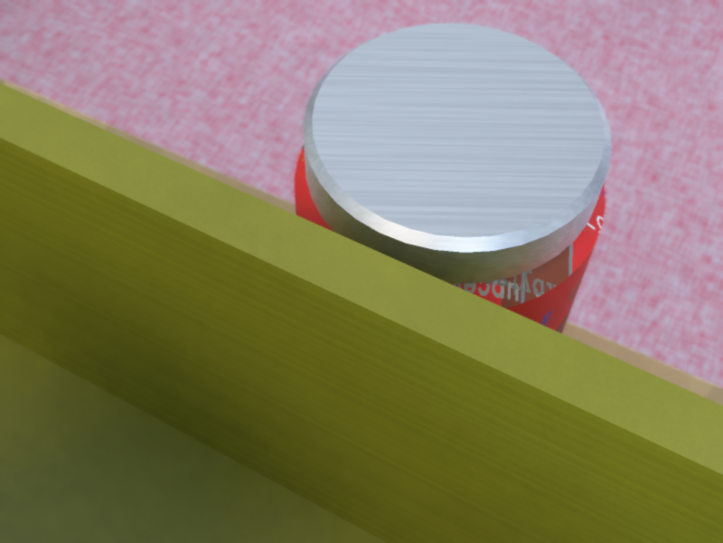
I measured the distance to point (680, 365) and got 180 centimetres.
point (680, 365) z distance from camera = 180 centimetres.
